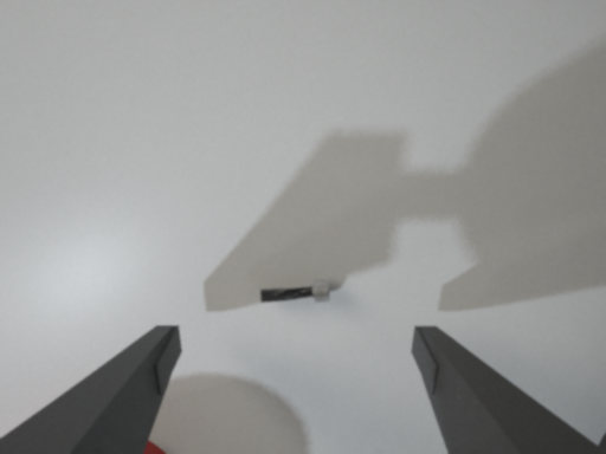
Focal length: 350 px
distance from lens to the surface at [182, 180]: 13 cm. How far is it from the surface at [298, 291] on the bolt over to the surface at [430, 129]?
It comes to 7.8 cm.
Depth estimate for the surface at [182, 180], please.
The answer is 13 cm.
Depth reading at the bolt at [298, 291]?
The depth is 13.8 cm.
